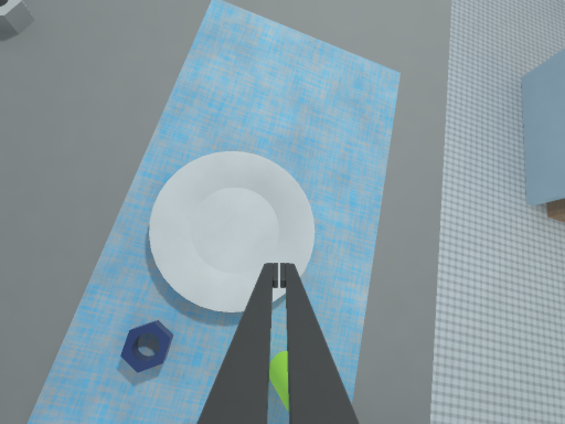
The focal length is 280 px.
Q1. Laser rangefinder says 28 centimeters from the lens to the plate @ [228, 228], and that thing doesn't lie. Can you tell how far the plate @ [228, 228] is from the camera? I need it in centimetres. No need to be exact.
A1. 28 centimeters

